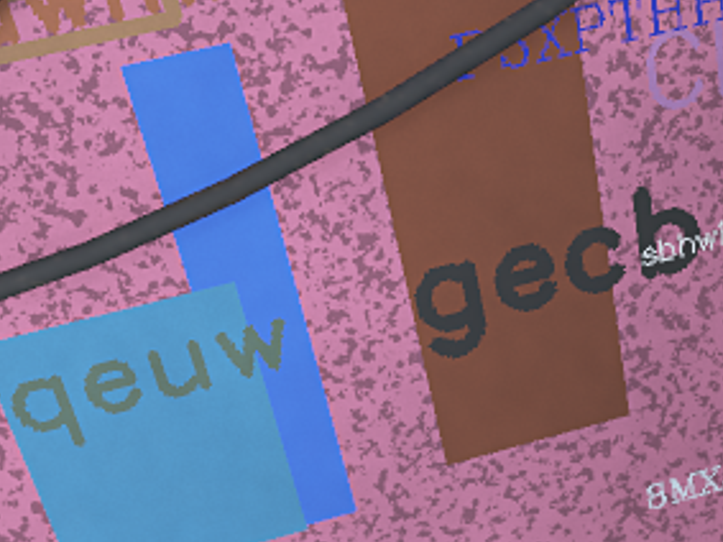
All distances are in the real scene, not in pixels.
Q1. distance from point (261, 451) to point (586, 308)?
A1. Around 7.5cm

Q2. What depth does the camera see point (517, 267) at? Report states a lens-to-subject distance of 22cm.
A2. 22cm

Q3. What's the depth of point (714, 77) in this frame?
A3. Around 21.2cm

